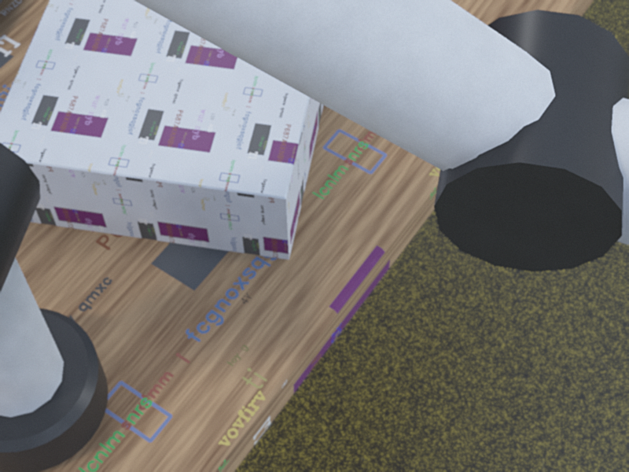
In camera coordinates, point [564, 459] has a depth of 128 cm.
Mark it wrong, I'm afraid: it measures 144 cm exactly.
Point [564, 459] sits 144 cm from the camera.
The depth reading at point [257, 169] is 59 cm.
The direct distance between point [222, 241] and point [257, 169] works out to 6 cm.
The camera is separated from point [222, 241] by 63 cm.
